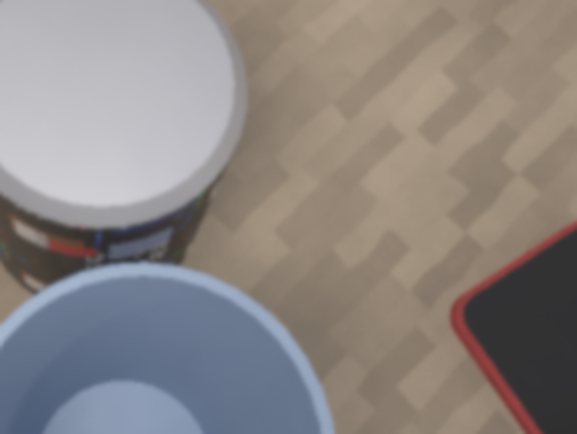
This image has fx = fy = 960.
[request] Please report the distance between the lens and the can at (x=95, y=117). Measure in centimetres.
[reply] 22.8
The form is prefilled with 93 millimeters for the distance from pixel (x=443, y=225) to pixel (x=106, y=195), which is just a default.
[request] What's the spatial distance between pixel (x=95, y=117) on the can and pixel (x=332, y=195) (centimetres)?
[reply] 14.2
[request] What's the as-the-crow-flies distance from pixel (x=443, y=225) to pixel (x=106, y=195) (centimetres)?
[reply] 16.9
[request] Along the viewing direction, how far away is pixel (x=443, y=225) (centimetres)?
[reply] 36.1
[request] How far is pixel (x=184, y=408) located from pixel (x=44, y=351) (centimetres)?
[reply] 7.6
